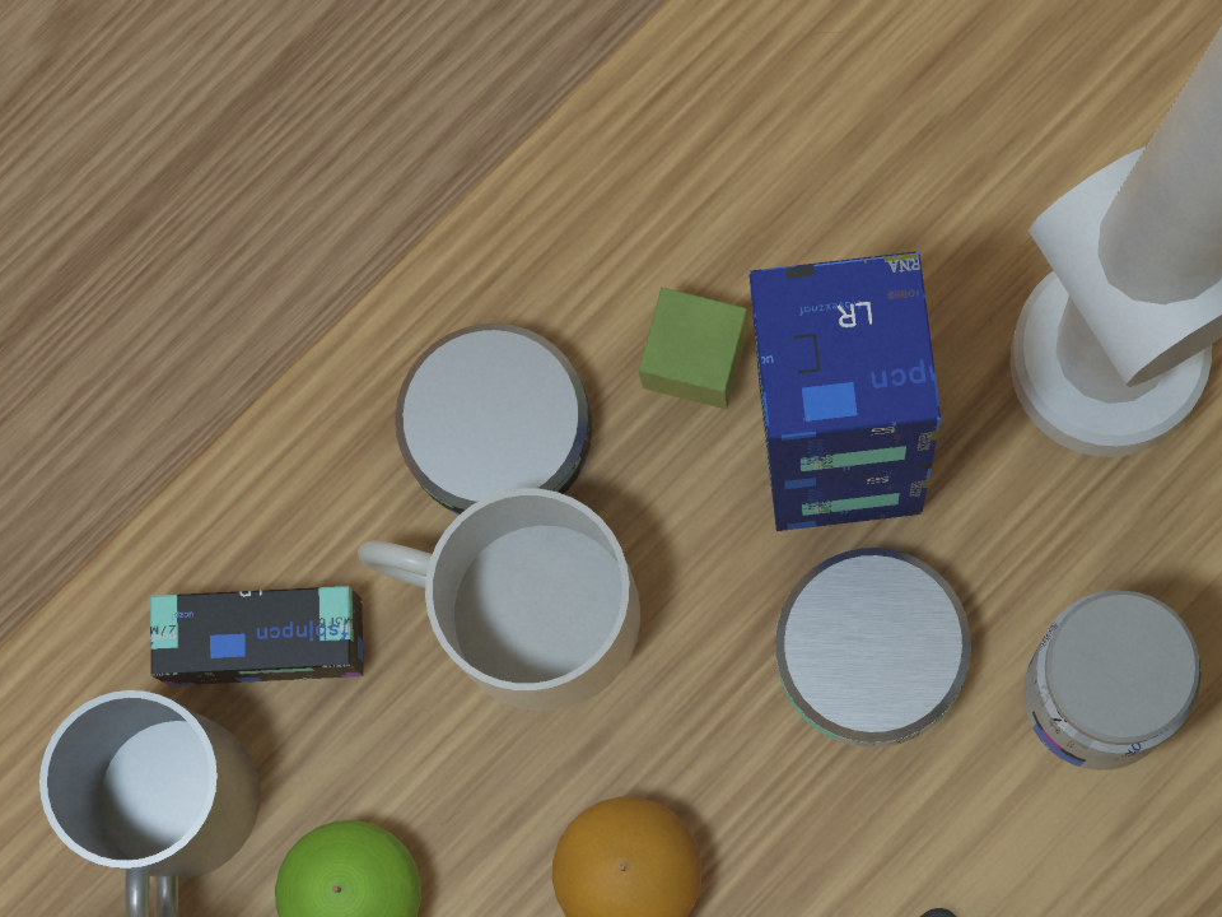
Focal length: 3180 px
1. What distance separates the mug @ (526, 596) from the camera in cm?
141 cm.
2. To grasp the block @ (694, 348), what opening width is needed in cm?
4 cm.
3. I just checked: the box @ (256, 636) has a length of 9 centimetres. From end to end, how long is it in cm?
9 cm.
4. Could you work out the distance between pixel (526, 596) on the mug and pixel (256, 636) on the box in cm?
12 cm.
